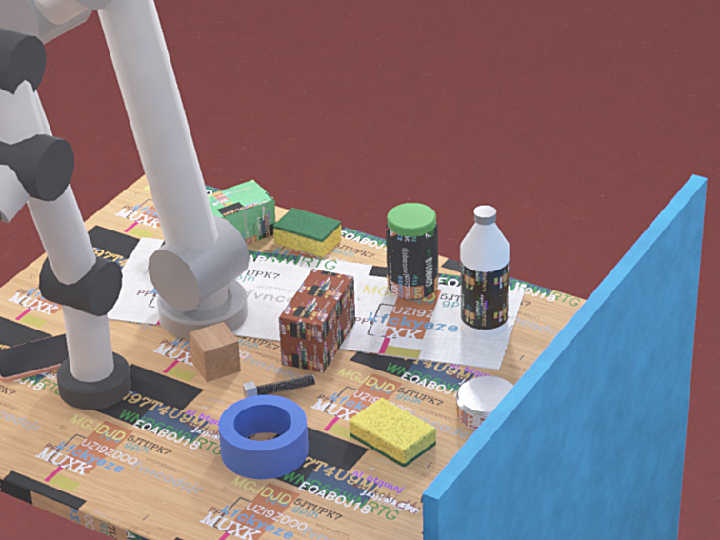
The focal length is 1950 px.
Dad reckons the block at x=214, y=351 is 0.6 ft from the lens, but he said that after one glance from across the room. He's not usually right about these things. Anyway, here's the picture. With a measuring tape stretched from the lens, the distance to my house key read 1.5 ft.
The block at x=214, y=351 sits 8.8 ft from the camera.
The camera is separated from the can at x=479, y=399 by 8.5 ft.
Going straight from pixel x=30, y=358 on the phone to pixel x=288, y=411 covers 1.4 ft.
